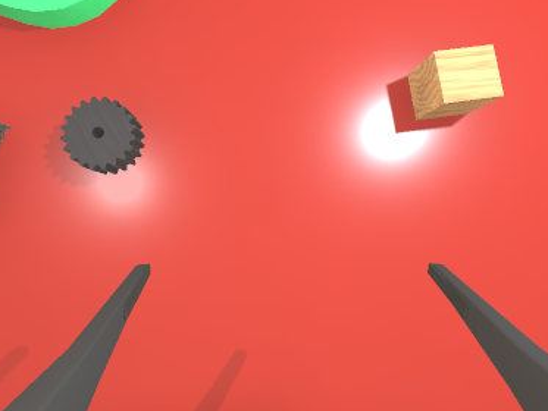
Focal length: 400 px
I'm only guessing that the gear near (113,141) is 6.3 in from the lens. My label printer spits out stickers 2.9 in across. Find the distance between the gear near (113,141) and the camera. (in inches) 8.7
